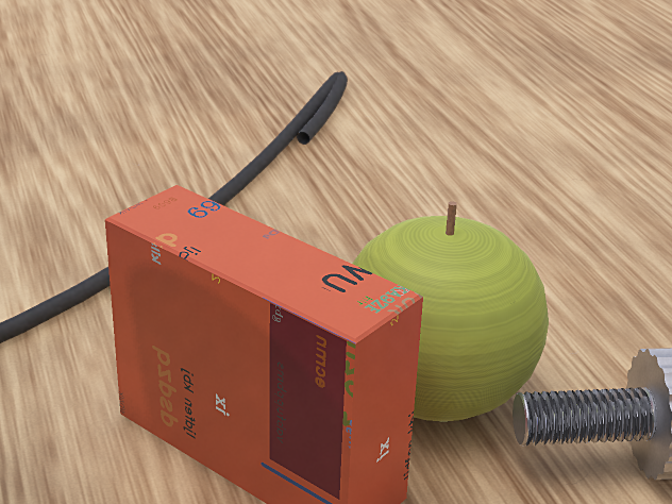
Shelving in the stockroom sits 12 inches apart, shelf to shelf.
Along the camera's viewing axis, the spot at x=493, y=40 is 25.9 inches out.
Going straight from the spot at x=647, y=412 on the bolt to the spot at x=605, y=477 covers 1 inch.
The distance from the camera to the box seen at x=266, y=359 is 12.3 inches.
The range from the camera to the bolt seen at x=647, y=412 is 13.5 inches.
